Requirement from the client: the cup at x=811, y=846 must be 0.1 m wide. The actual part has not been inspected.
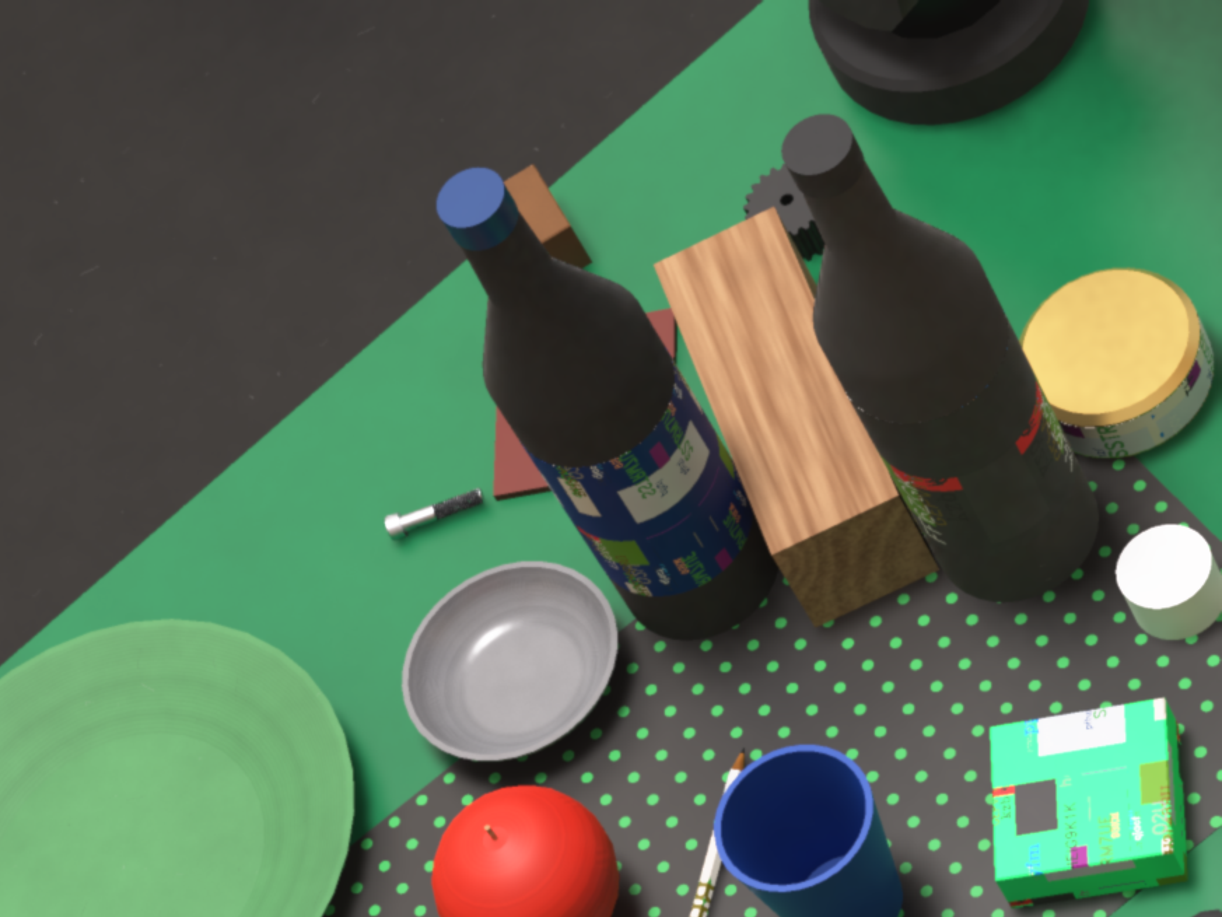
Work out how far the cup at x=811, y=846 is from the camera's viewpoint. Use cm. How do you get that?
True span ≈ 9.4 cm
Opposite edges: (742, 772), (898, 914)
Span in the image = √((898 − 742)² + (914 − 772)²) = 211 px
Focal length ≈ 5120 px
Depth = focal length × true span ÷ span in the image = 5120 × 9.4 ÷ 211 = 228.1 cm
